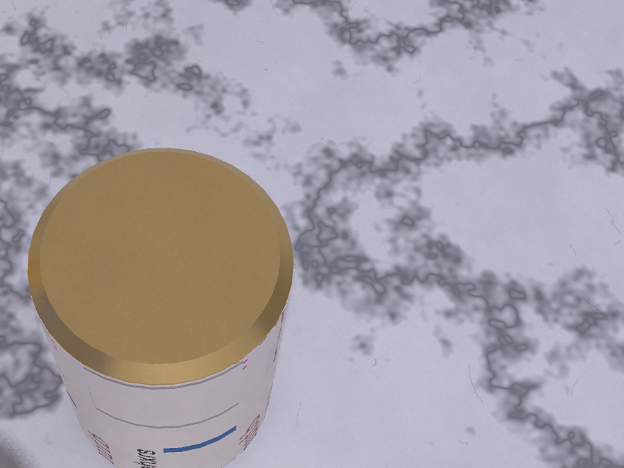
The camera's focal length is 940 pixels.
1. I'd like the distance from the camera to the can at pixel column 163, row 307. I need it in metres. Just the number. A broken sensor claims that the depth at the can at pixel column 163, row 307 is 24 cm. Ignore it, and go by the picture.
0.25
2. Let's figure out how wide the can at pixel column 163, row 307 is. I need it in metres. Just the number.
0.071
